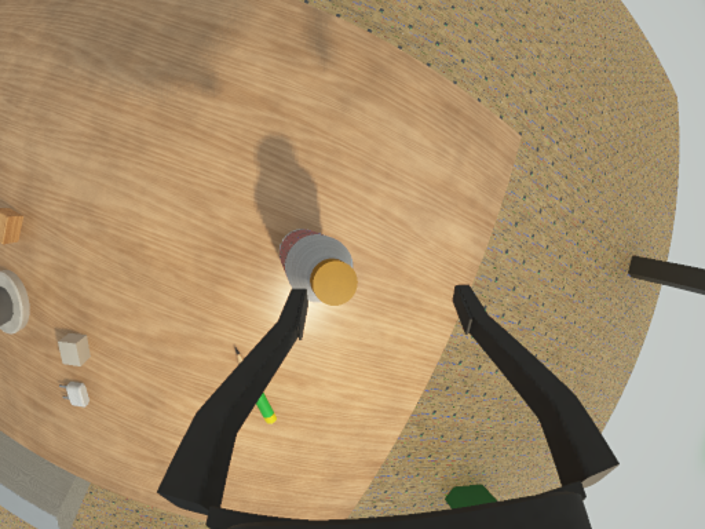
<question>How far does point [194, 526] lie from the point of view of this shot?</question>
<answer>133.2 centimeters</answer>
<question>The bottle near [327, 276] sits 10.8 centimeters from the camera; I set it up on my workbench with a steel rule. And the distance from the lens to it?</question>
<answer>10.8 centimeters</answer>
